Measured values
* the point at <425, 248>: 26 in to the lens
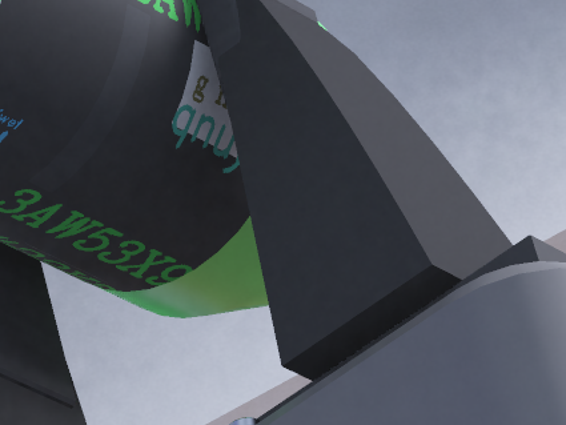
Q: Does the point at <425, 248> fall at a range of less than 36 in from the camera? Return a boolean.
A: True
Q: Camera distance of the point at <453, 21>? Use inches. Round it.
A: 38
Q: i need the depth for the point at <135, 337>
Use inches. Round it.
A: 37
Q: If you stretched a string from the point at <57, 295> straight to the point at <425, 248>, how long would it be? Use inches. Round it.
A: 11
